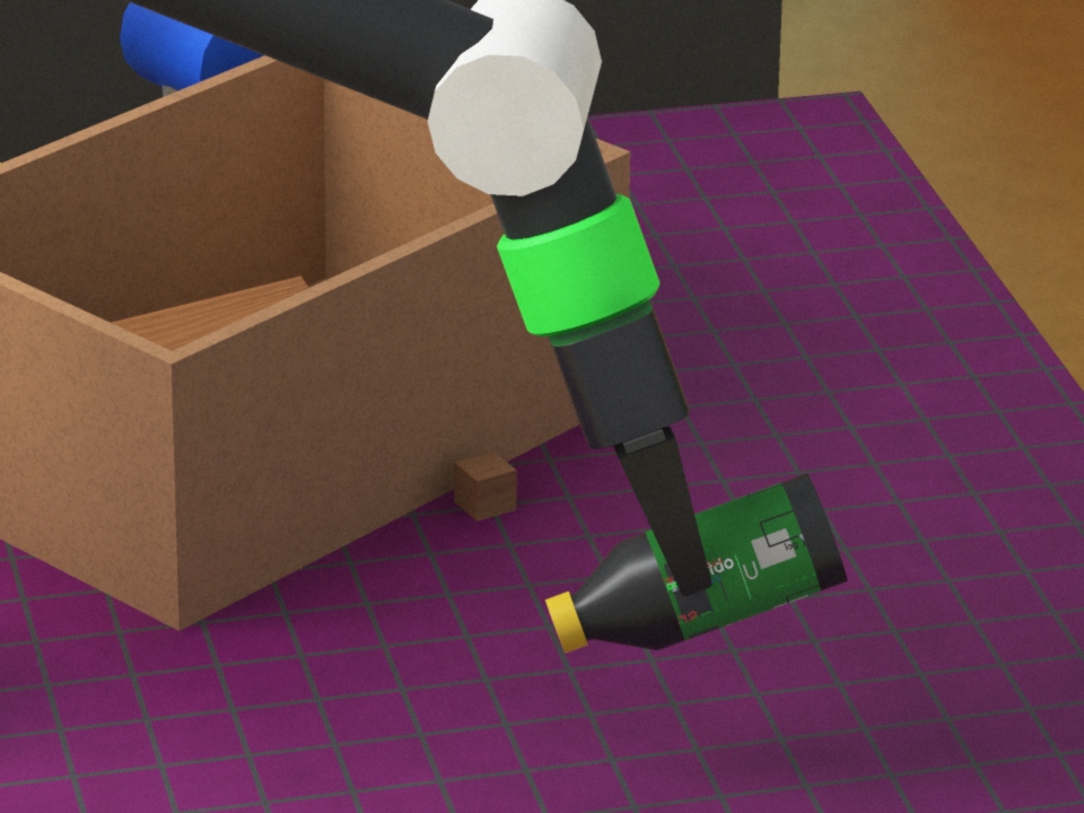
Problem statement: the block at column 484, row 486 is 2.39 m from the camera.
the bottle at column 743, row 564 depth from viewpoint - 2.11 m
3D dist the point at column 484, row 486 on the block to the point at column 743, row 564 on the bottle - 0.31 m
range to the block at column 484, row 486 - 2.39 m
